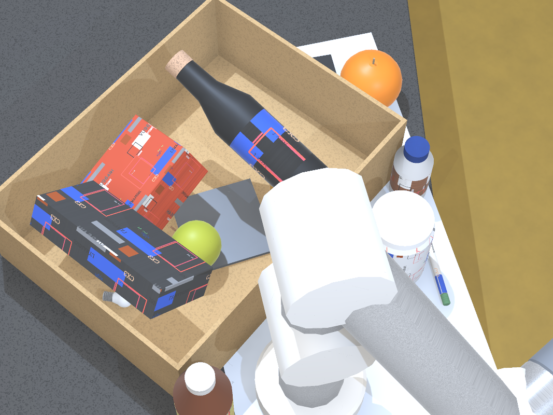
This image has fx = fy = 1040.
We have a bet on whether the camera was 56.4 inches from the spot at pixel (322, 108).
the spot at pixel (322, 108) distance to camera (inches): 51.9
